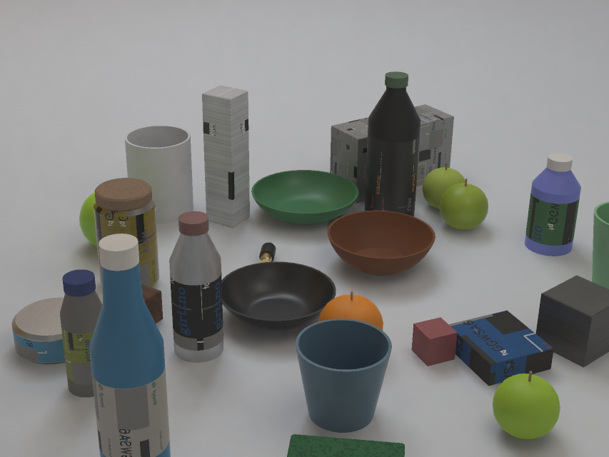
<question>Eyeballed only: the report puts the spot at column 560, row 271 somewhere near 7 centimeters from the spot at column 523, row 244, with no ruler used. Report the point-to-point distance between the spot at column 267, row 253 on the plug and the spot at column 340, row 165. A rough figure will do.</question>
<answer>24 centimeters.</answer>
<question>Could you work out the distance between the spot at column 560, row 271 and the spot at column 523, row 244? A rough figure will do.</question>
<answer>8 centimeters.</answer>
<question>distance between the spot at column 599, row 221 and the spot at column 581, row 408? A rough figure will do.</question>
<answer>24 centimeters.</answer>
